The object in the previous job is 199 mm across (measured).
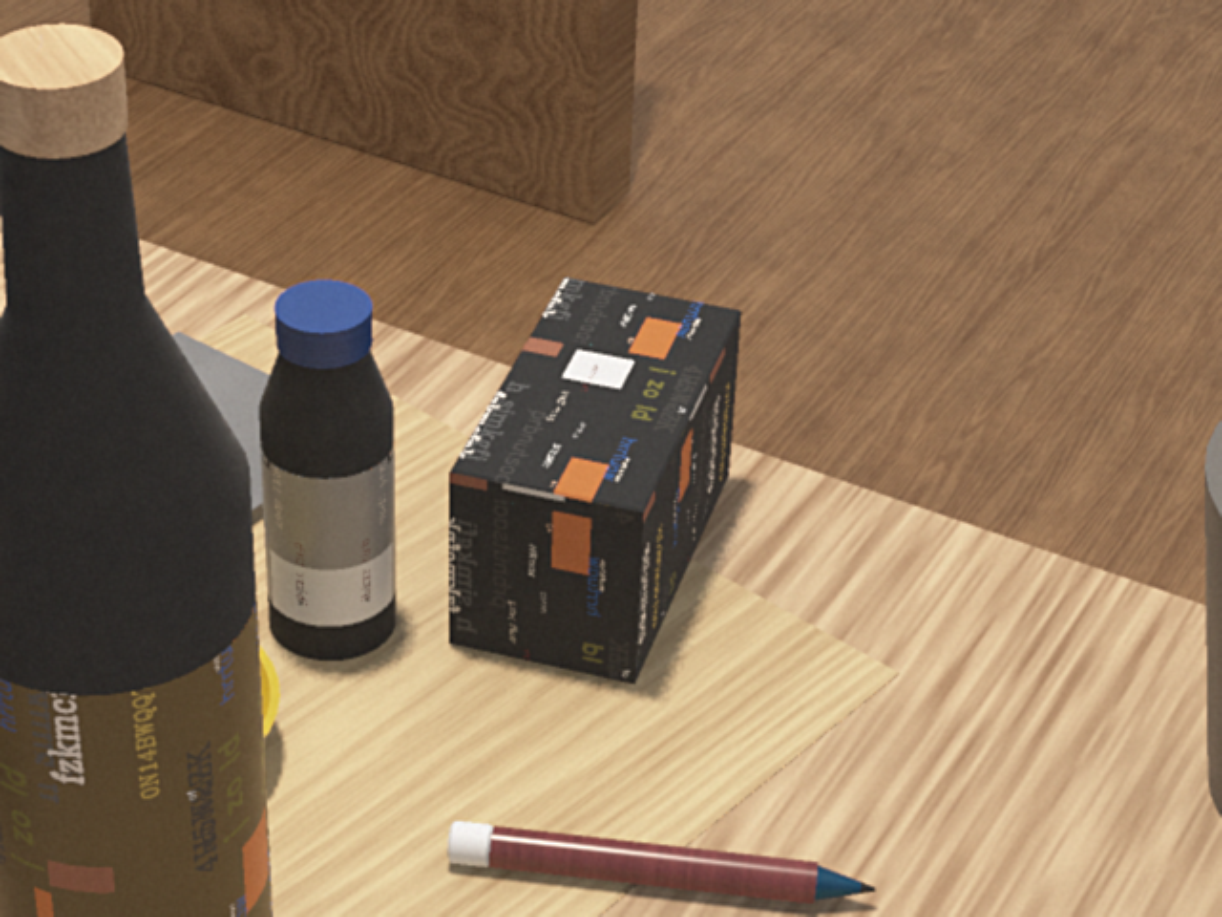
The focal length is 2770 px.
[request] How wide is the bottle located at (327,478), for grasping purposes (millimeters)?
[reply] 41 mm
